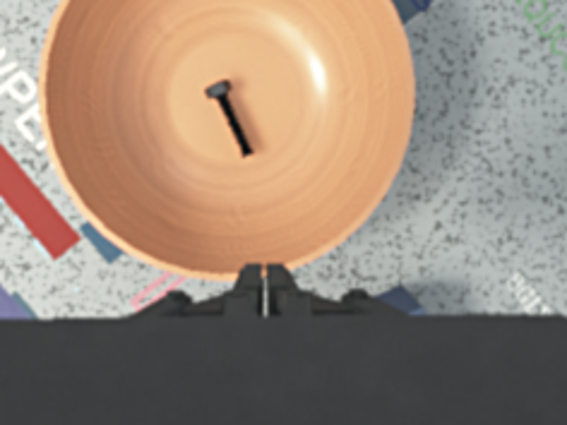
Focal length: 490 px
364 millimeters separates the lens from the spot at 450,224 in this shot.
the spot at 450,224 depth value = 364 millimeters
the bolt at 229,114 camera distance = 322 millimeters
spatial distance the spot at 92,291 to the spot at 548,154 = 341 millimeters
